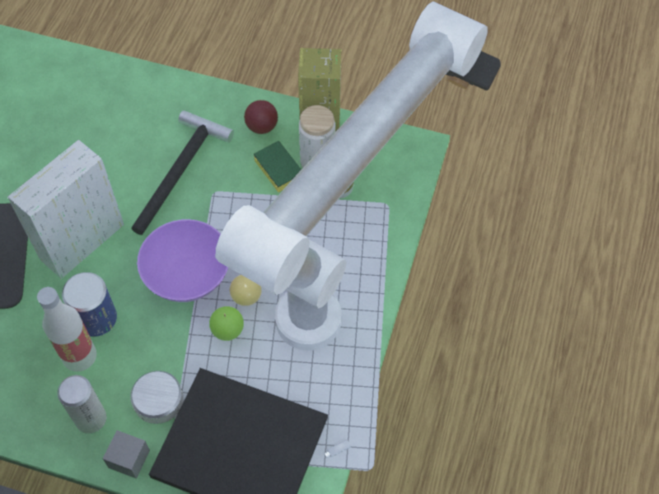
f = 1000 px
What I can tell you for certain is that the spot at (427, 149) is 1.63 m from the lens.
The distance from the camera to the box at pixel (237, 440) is 1.36 m.
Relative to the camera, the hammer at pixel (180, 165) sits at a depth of 1.59 m.
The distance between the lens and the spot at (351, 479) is 2.09 m.
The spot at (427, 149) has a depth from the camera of 1.63 m.
